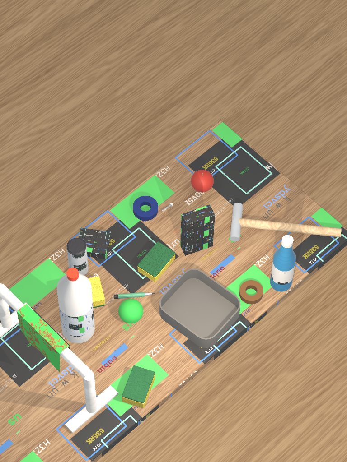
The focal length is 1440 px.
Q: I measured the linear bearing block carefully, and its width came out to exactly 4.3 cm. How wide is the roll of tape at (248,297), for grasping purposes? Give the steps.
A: Distance from the camera ≈ 390.0 cm
Edges: (239, 292), (263, 292)
Size in pixels = 263 - 239 = 24 px
Real size = distance from the camera × size in pixels / focal length = 390.0 × 24 / 1440 = 6.5 cm
